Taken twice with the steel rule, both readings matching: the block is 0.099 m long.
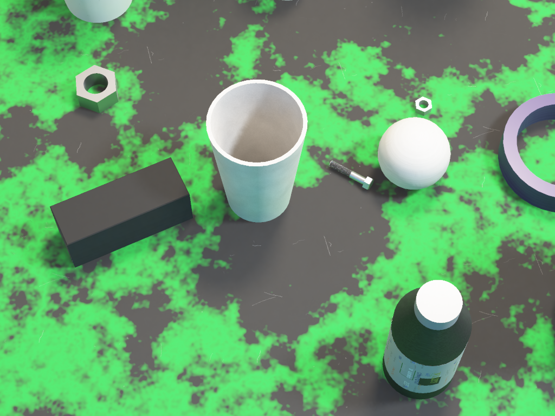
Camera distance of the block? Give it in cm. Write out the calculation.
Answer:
Actual size = 9.9 cm (from the question)
Edge pixels: (62, 237), (185, 185)
Apparent size = √((185 - 62)² + (237 - 185)²) = 134 px
Focal length ≈ 1160 px
Distance = focal length · actual size / apparent size = 1160 · 9.9 / 134 = 85.7 cm
